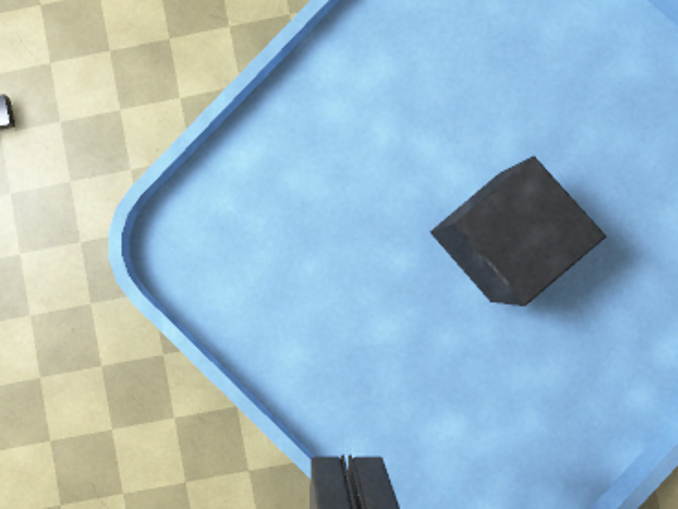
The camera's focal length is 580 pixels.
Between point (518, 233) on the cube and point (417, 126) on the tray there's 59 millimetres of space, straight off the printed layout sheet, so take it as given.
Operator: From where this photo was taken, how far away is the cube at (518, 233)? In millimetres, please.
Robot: Roughly 188 millimetres
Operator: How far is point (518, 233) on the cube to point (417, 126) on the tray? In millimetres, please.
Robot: 59 millimetres
